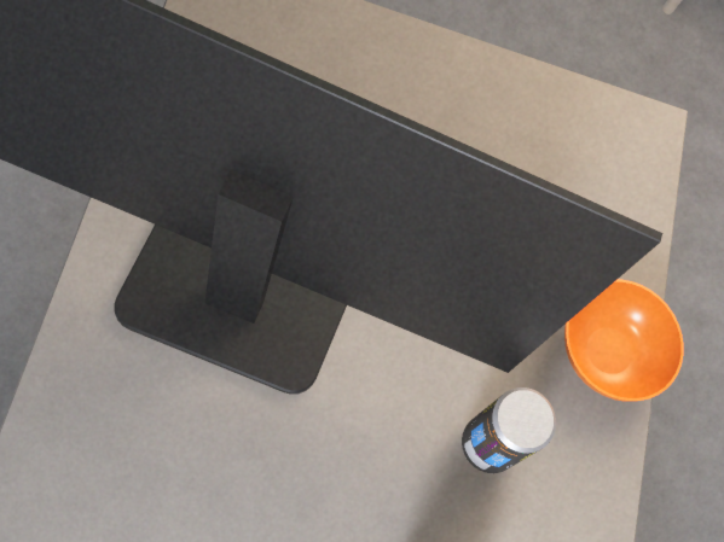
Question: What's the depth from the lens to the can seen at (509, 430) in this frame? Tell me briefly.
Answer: Roughly 99.3 cm from the viewpoint.

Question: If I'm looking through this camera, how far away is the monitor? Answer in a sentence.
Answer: I'd estimate 79 cm.

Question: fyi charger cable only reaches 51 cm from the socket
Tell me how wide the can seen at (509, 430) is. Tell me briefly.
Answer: About 6.1 cm across.

